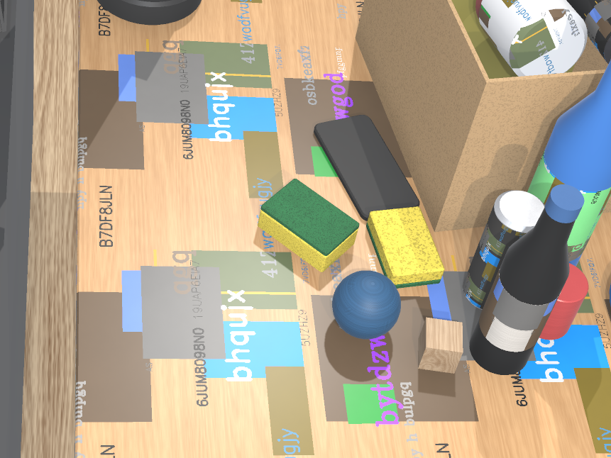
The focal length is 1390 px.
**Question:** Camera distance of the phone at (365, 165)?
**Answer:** 1.5 m

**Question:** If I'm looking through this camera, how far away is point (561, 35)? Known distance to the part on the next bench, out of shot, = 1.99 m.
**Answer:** 1.42 m

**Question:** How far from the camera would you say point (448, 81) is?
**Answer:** 1.38 m

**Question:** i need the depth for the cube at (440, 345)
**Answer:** 1.32 m

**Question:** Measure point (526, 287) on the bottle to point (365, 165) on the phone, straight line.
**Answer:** 0.3 m

